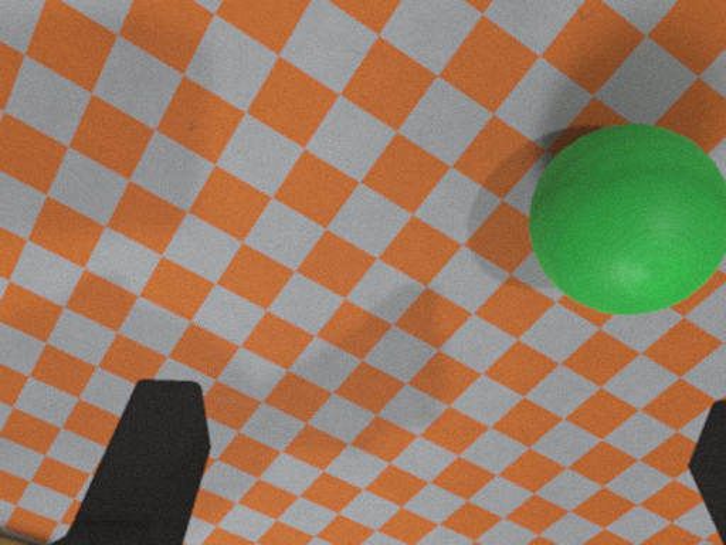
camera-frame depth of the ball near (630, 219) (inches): 5
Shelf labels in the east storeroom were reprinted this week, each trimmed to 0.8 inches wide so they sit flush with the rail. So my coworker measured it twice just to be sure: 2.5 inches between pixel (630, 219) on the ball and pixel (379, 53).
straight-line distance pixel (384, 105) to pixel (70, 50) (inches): 2.8
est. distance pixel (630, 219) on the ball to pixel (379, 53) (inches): 2.5
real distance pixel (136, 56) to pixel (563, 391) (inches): 5.7
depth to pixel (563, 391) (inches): 8
